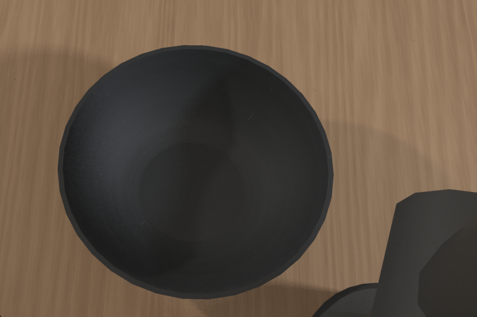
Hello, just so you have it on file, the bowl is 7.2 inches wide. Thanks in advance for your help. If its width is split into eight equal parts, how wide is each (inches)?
That comes to 0.9 inches.
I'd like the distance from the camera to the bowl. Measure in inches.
22.4 inches from the camera.
